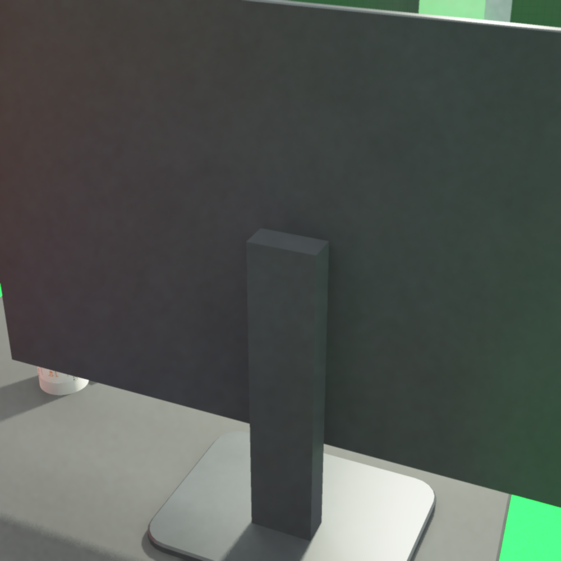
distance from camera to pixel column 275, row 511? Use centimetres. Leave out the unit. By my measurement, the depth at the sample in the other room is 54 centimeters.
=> 82.7
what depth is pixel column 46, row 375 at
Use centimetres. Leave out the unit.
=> 102
